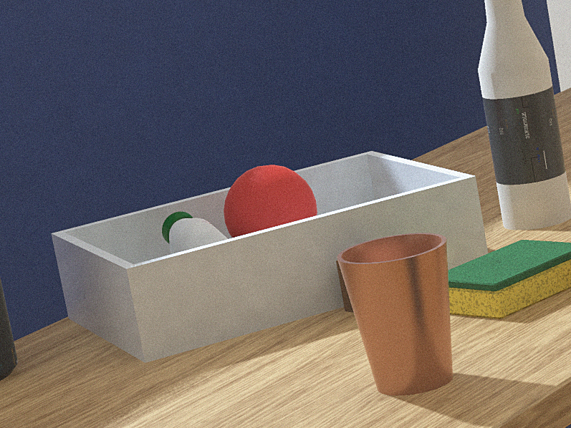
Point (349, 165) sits 198 centimetres from the camera.
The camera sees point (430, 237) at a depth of 155 centimetres.
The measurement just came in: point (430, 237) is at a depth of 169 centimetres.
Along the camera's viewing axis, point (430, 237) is 169 centimetres out.
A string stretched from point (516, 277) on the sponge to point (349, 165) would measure 37 centimetres.
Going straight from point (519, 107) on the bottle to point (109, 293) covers 43 centimetres.
